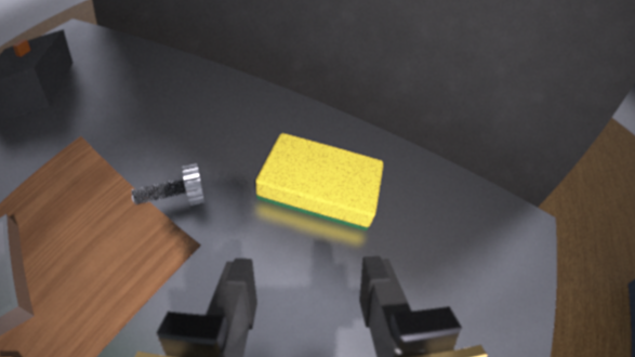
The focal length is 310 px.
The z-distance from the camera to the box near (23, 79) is 305 mm.
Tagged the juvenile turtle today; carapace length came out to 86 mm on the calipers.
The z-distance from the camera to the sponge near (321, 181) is 297 mm.
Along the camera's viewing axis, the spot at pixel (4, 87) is 294 mm out.
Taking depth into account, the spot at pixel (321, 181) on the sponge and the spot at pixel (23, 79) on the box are 465 mm apart.
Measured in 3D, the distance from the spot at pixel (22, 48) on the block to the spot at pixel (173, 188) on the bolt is 414 mm.
